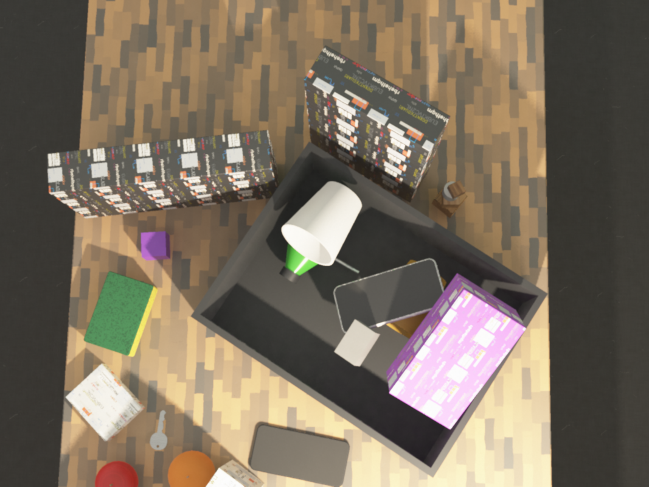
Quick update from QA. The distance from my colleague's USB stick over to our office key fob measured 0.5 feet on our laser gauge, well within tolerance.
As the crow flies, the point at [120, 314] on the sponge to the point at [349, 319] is 1.1 feet.
